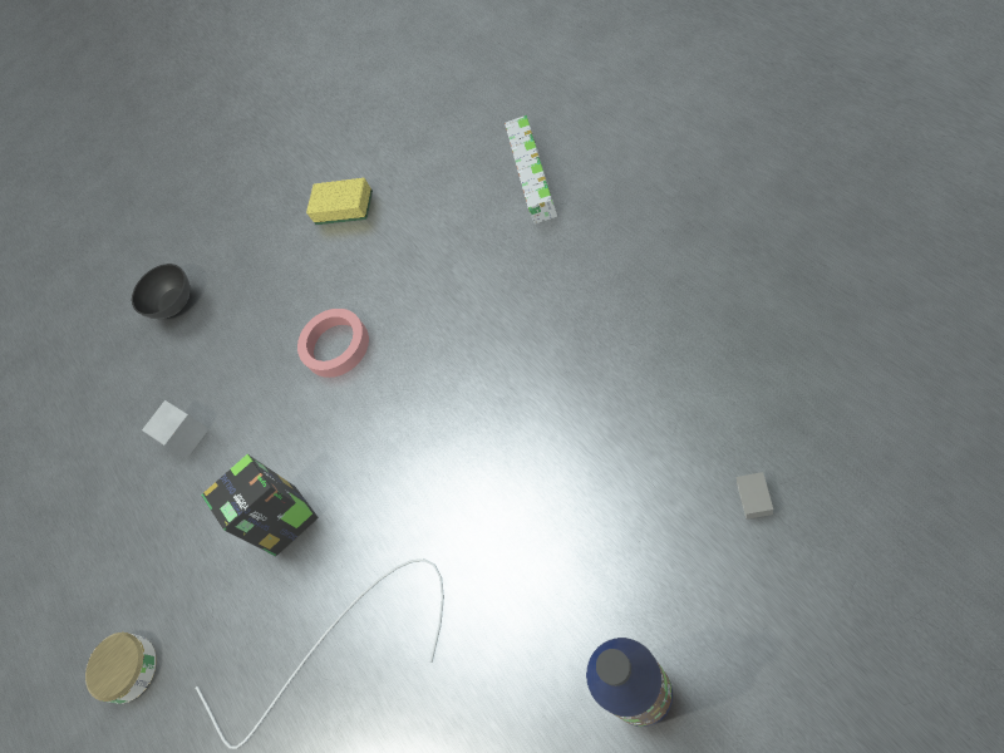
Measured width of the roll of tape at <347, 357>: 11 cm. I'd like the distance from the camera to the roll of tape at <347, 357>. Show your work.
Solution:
True span ≈ 11.0 cm (from the question)
Endpoints: (308, 367), (358, 318)
Span in pixels = √((358 − 308)² + (367 − 318)²) = 70 px
Focal length ≈ 800 px
Distance from the camera = focal length × true span / span in pixels = 800 × 11.0 / 70 = 125.7 cm
